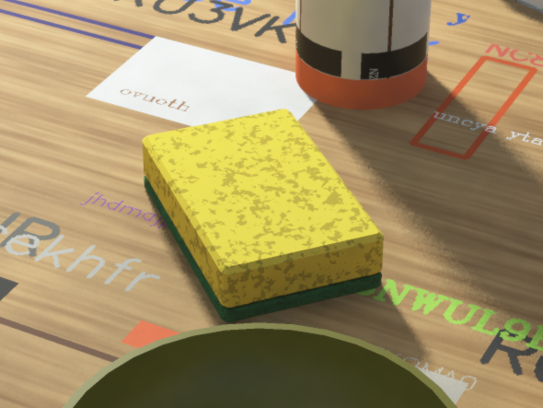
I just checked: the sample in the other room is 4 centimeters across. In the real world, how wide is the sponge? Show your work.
Distance from the camera: about 67.1 cm
Endpoints: (171, 233), (350, 191)
Size in pixels = sqrt((350 - 171)^2 + (233 - 191)^2) = 184 px
Focal length: about 1730 px
Physical size = distance from the camera * size in pixels / focal length = 67.1 * 184 / 1730 = 7.1 cm
